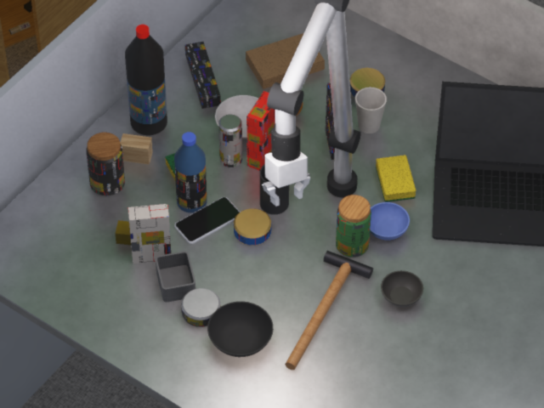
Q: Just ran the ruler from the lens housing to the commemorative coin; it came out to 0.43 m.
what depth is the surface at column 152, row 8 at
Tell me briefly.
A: It's 4.43 m away.
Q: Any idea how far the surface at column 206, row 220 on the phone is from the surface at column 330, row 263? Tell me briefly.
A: Just about 0.3 m.
